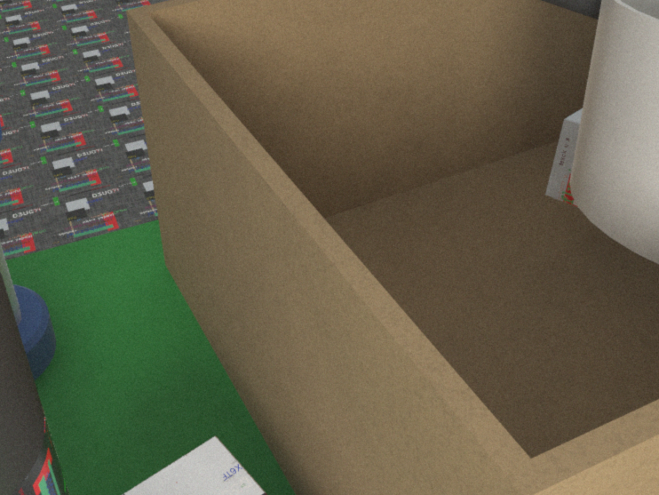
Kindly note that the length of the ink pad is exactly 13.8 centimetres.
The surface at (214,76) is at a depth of 58.7 centimetres.
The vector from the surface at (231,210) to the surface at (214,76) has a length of 16.4 centimetres.
